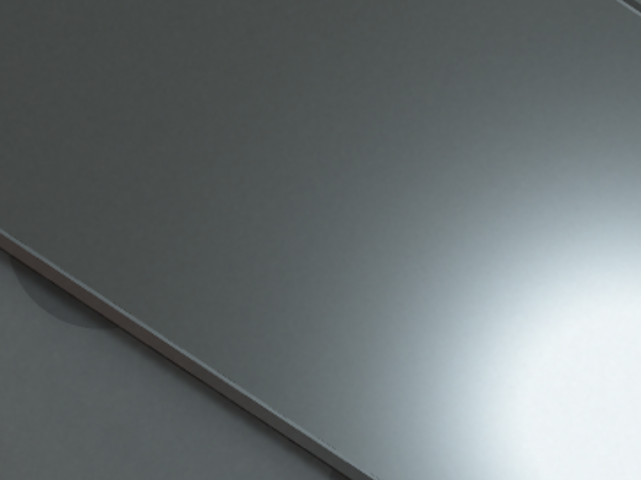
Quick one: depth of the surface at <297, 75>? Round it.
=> ~31 cm
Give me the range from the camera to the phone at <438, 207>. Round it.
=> ~31 cm
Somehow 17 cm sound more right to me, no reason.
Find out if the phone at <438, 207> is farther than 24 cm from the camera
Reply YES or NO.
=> YES
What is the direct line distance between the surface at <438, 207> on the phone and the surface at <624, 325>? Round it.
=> ~3 cm
